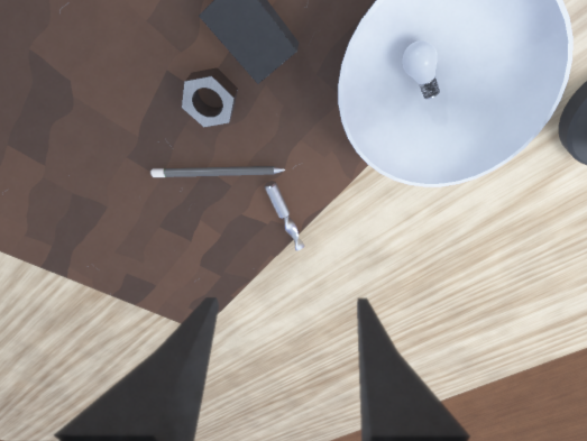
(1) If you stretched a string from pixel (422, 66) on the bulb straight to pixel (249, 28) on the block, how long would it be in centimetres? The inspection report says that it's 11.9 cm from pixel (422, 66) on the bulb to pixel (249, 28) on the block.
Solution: According to the information above, 11.9 cm.
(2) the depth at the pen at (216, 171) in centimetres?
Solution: The depth is 36 cm.
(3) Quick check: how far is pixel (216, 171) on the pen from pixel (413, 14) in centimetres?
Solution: I get 20.1 cm.
